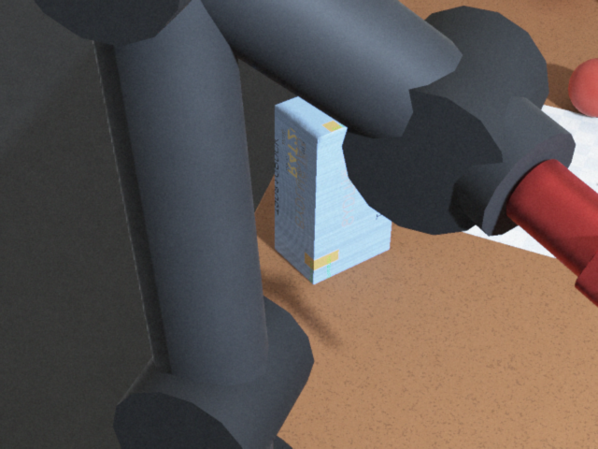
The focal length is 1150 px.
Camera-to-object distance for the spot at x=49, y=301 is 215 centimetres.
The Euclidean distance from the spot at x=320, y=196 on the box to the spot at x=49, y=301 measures 123 centimetres.
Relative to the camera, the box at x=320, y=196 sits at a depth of 103 centimetres.
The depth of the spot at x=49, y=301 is 215 centimetres.
